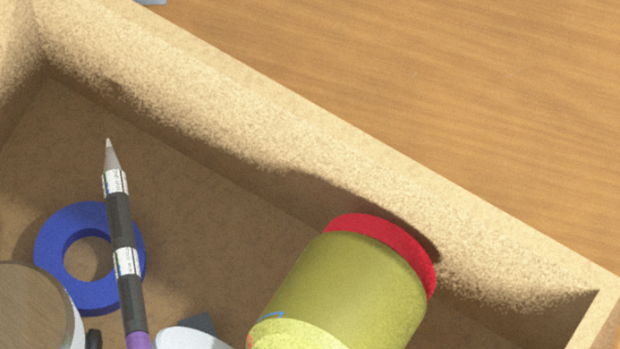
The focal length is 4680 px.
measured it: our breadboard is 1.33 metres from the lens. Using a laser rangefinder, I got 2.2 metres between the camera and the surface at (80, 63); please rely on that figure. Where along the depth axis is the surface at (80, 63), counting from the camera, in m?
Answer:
2.2 metres
